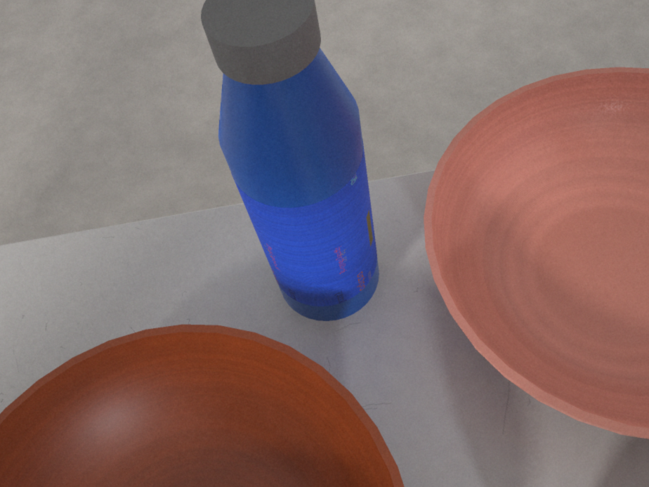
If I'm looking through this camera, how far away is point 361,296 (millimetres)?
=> approximately 273 mm
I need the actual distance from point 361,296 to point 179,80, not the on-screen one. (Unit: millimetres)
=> approximately 1283 mm
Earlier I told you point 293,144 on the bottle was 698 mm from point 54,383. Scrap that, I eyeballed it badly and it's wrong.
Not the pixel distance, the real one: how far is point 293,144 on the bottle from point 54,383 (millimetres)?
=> approximately 127 mm
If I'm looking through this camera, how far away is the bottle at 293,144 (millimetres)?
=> approximately 186 mm
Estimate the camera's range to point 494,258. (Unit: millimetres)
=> approximately 276 mm
